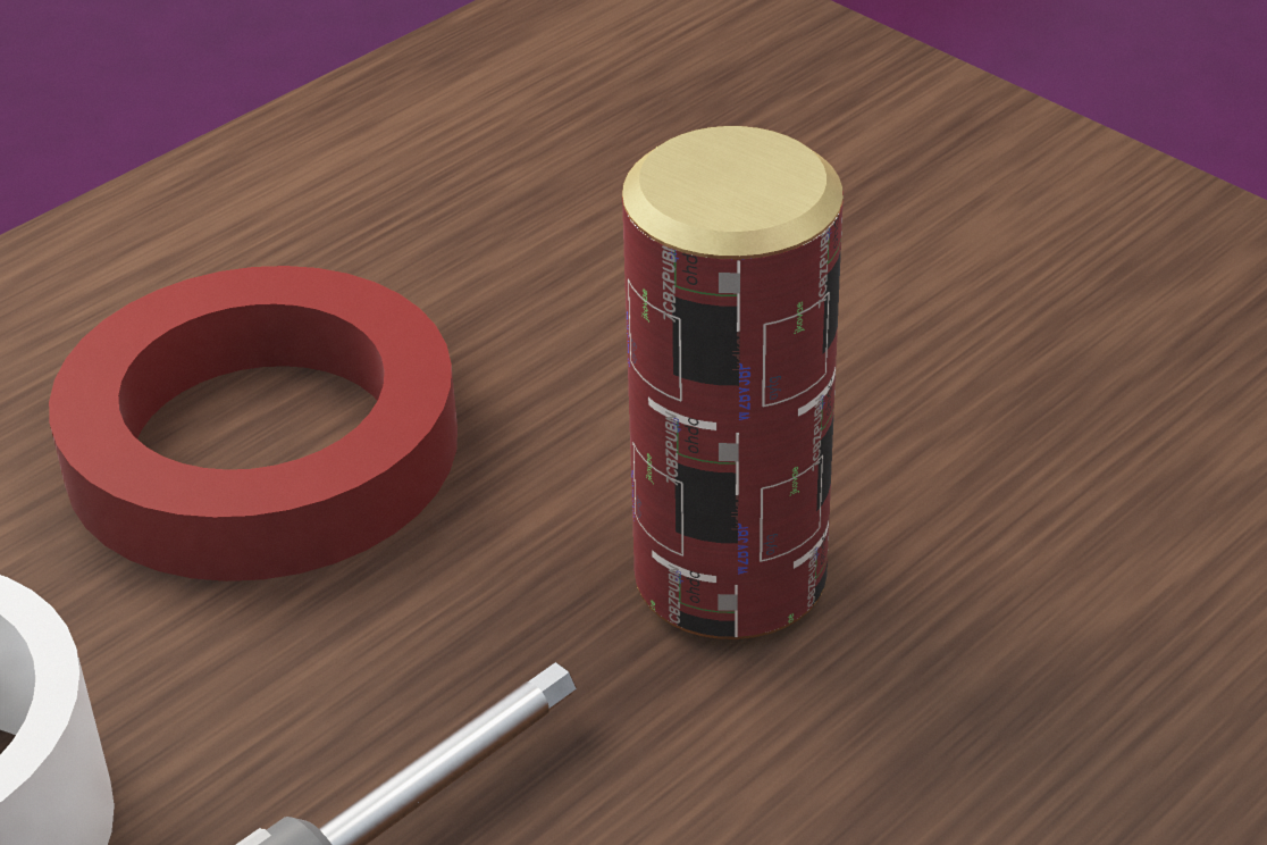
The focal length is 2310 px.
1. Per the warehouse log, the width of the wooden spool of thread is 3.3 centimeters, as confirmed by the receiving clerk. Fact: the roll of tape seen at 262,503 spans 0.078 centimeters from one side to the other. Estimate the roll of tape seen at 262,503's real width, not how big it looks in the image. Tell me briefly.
It looks closer to 11.1 centimeters, so I'd double-check that 0.078 centimeters.
